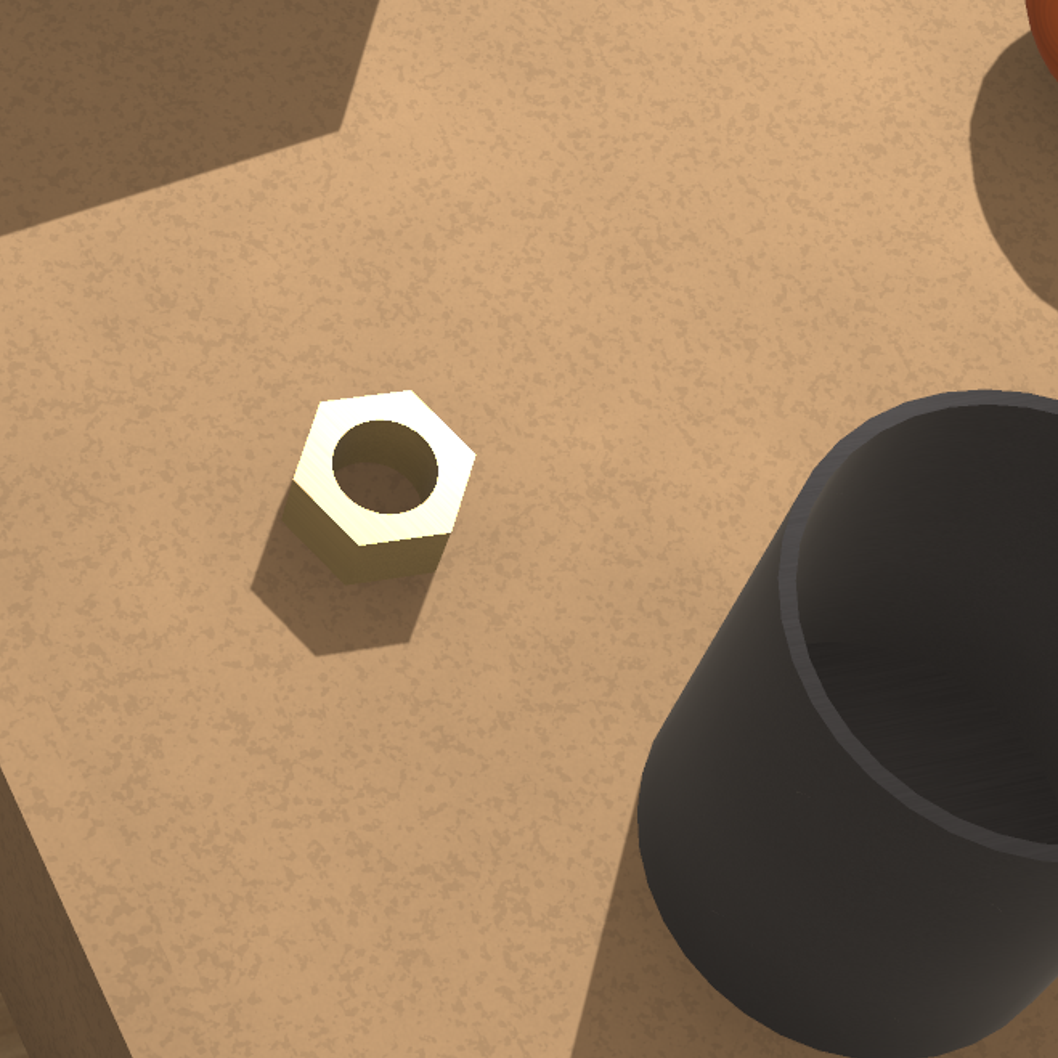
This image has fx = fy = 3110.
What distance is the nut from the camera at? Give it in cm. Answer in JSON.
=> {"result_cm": 61.6}
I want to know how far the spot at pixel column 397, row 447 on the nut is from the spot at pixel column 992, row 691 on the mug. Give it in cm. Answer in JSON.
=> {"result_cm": 12.6}
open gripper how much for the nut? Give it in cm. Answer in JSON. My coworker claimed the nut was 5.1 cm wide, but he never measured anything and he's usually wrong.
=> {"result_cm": 3.2}
